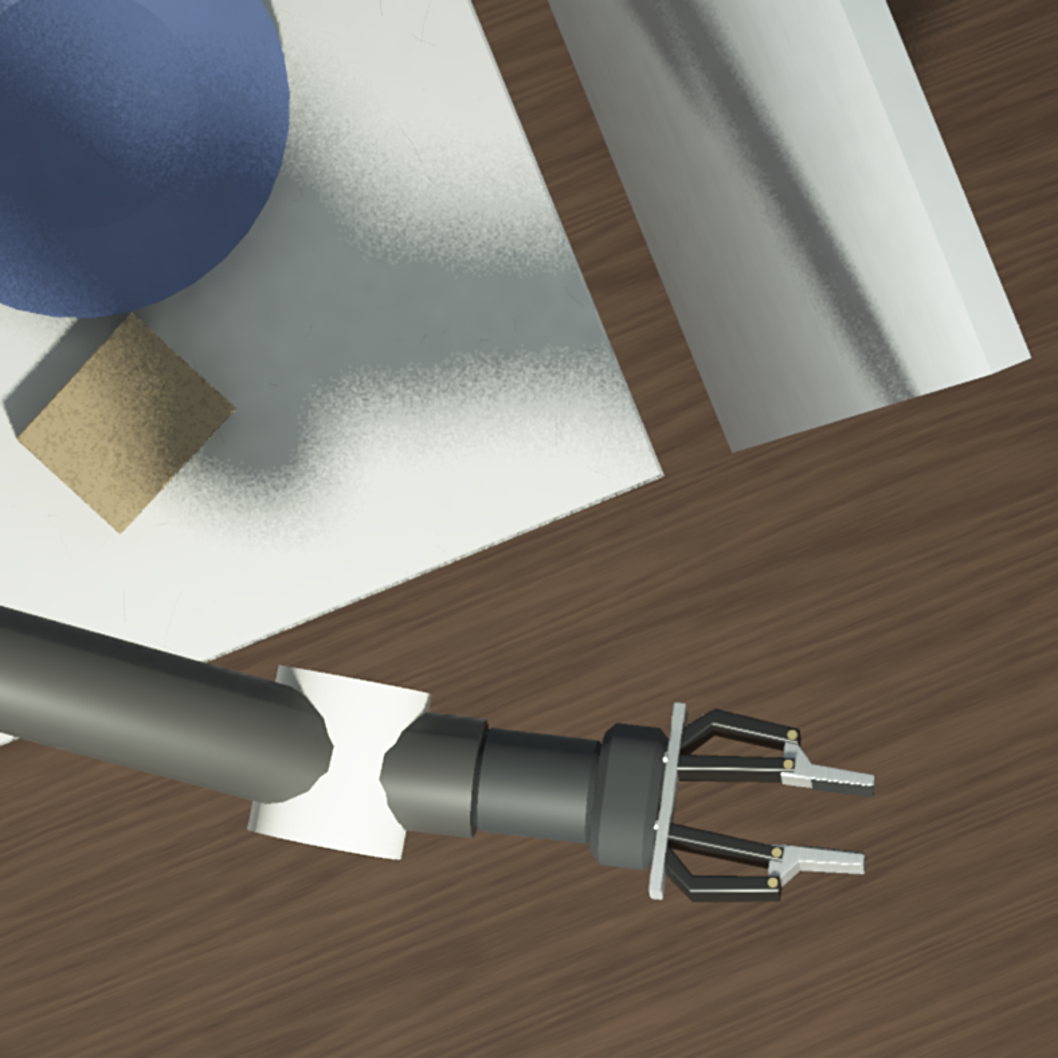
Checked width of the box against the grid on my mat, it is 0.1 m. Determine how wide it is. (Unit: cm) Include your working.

Actual size = 10.0 cm (given)
No estimate is needed, so the answer is 10.0 cm.
